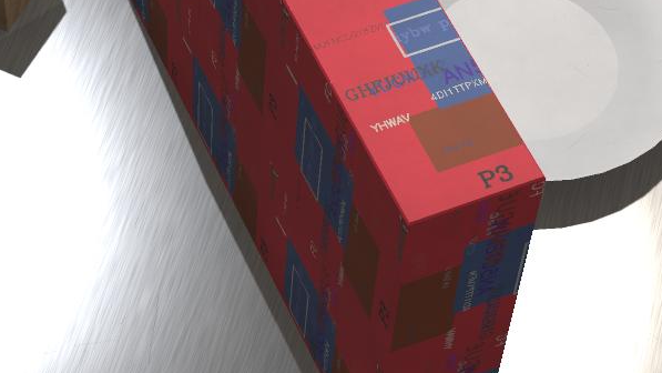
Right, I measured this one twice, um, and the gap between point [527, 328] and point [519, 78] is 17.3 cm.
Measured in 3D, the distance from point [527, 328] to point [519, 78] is 17.3 cm.
